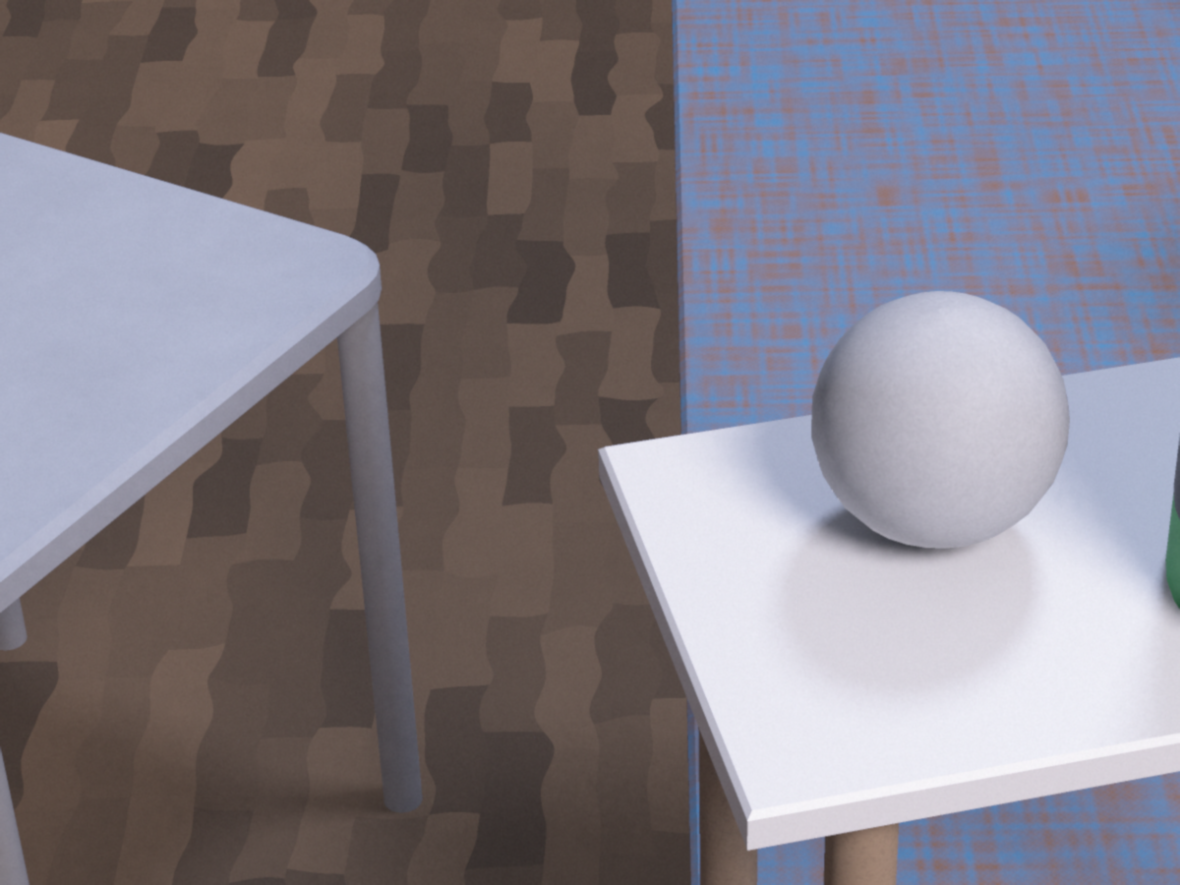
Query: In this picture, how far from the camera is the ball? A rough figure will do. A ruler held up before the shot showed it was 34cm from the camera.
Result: 34cm
